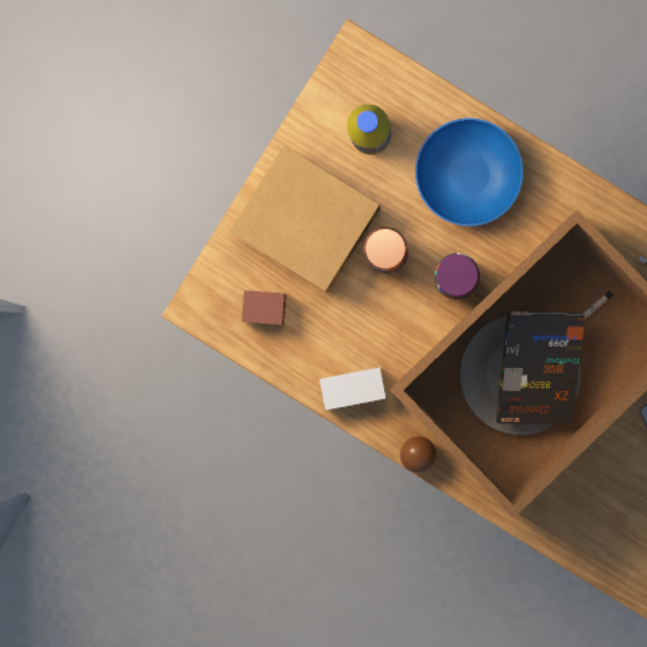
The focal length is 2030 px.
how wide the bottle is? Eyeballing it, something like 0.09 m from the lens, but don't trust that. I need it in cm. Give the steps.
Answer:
Depth ≈ 298.5 cm
Endpoints: (348, 129), (390, 129)
Apparent span = 390 - 348 = 42 px
Actual span = depth · apparent span / focal length = 298.5 · 42 / 2030 = 6.2 cm
